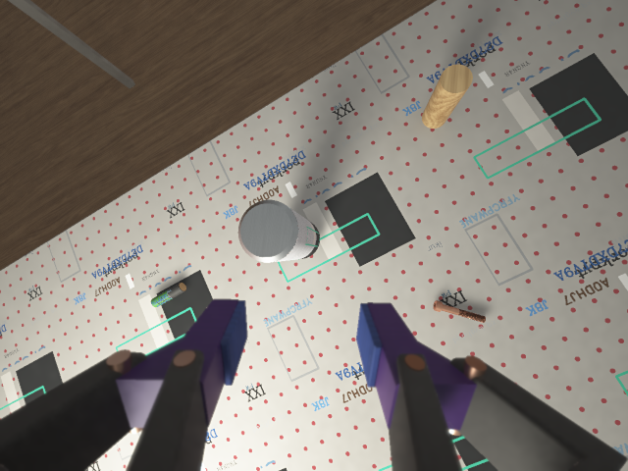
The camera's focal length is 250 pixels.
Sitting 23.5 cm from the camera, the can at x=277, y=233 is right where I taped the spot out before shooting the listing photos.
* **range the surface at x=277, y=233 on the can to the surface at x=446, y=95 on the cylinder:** 26 cm.
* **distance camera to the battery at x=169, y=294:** 40.3 cm.
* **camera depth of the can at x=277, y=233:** 23.5 cm.
